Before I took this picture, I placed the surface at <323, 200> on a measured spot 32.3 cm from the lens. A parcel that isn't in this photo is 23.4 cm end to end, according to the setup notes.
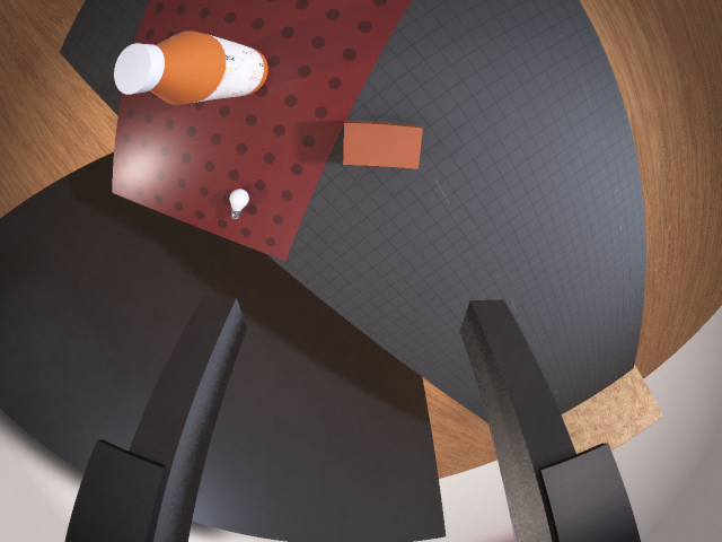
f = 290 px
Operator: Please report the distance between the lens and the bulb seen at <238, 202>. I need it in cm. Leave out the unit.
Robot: 29.7
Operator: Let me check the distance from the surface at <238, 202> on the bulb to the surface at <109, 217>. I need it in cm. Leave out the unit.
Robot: 49.4
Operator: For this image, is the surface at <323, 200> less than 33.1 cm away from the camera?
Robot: yes
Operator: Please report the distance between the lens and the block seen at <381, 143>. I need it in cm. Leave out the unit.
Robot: 25.6
